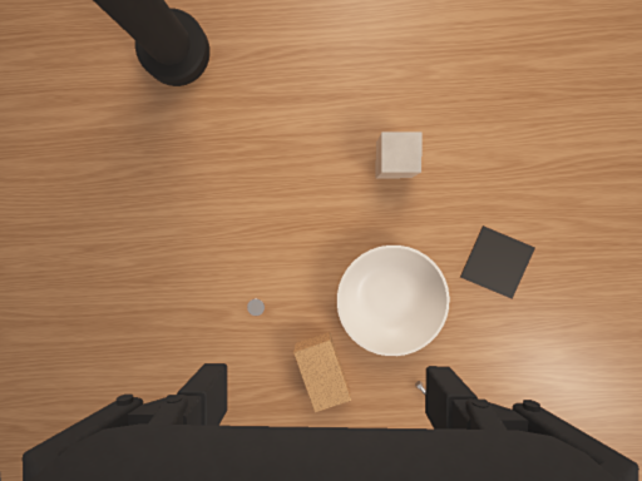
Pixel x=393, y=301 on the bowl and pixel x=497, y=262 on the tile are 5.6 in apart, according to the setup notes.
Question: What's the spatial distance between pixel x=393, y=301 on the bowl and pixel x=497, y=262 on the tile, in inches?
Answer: 5.6 in

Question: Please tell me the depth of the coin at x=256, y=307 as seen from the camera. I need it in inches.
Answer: 17.1 in

